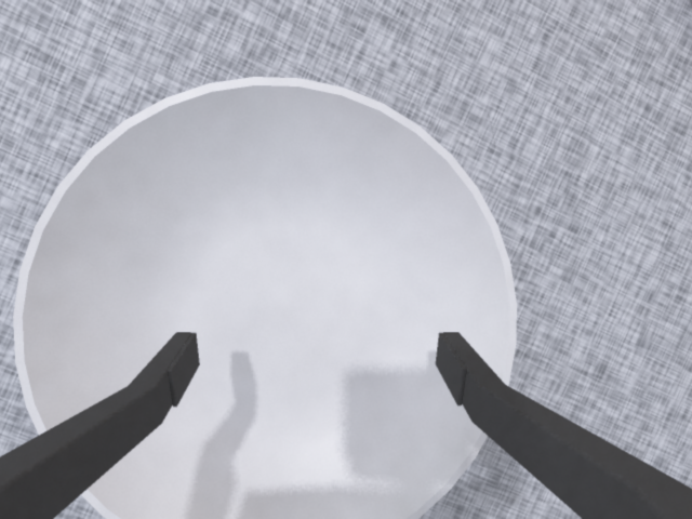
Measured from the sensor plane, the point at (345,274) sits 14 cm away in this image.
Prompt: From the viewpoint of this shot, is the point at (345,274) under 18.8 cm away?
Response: yes

